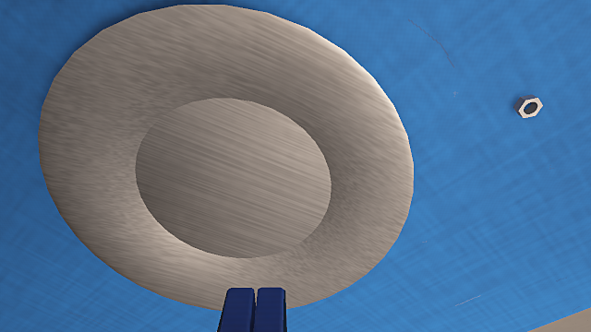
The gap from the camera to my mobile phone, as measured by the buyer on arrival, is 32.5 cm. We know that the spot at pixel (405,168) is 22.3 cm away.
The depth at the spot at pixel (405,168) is 22.3 cm.
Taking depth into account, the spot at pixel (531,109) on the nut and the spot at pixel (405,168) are 9.3 cm apart.
